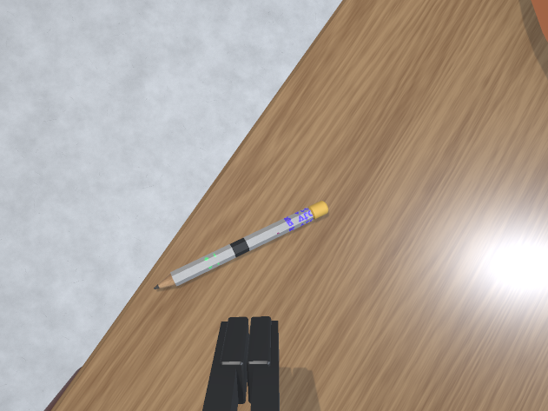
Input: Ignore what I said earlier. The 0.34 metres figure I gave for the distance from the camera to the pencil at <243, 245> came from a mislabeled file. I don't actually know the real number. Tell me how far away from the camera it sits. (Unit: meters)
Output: I'd say 0.219 m.
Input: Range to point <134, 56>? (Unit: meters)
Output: That's 1.016 m.
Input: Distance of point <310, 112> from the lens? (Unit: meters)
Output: It's 0.24 m away.
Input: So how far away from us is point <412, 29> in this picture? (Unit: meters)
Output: It's roughly 0.258 m from the lens.
